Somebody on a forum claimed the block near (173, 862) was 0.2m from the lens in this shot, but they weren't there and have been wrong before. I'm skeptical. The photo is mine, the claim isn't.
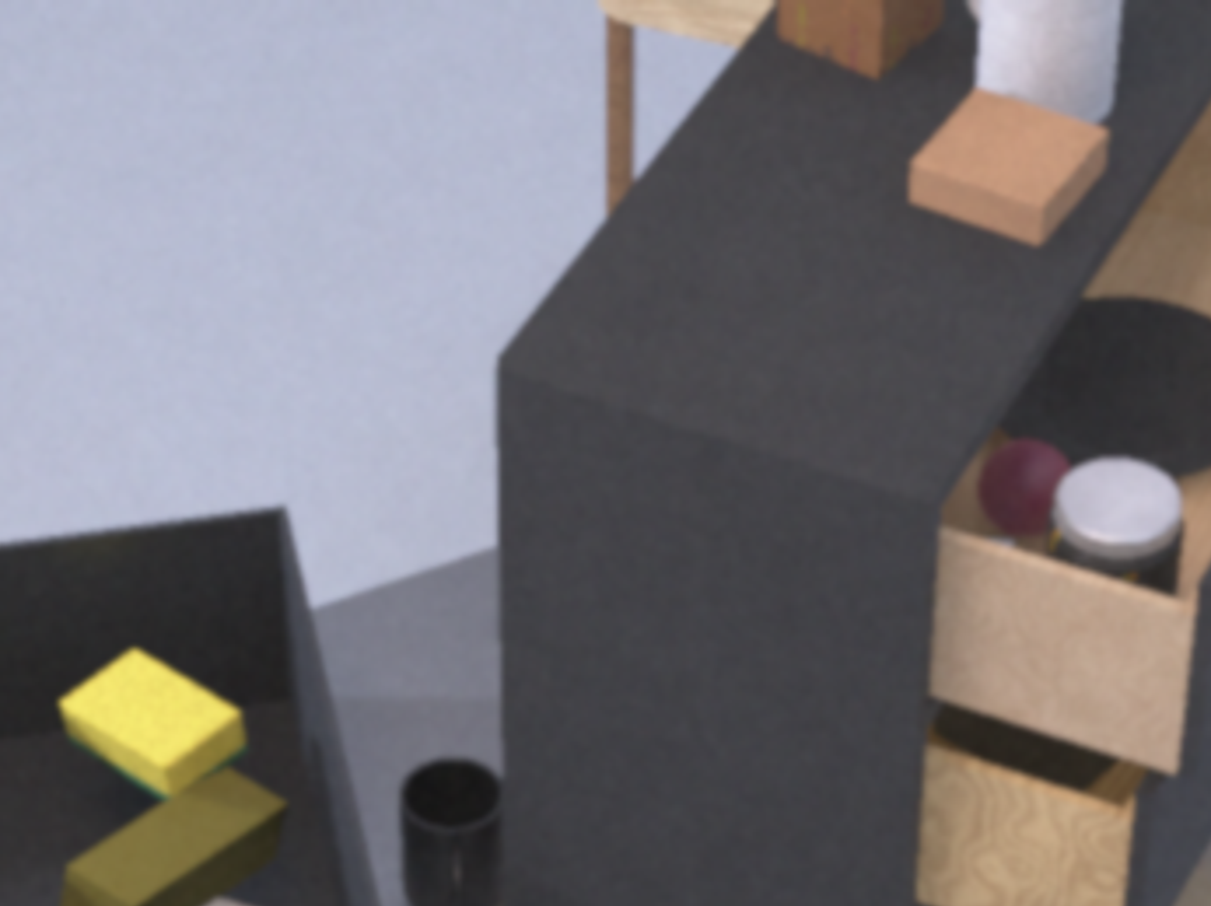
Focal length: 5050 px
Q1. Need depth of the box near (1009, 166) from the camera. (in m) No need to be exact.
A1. 2.9m

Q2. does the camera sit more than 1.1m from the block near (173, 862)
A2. yes

